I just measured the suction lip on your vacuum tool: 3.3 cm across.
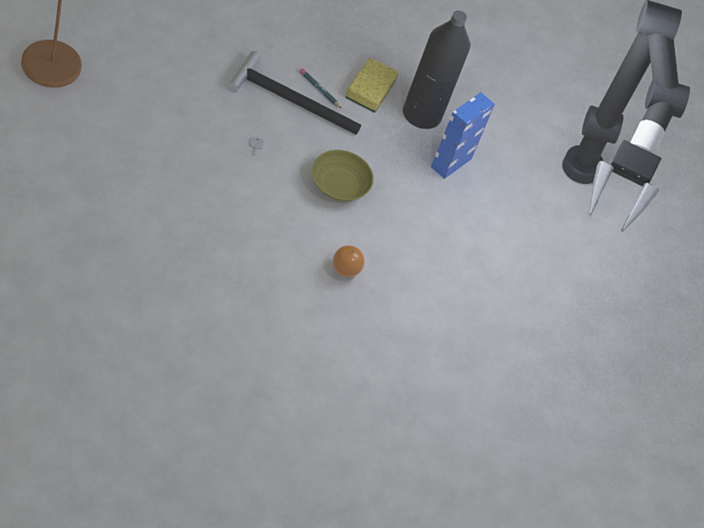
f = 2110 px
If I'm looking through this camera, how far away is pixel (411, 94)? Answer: 448 cm
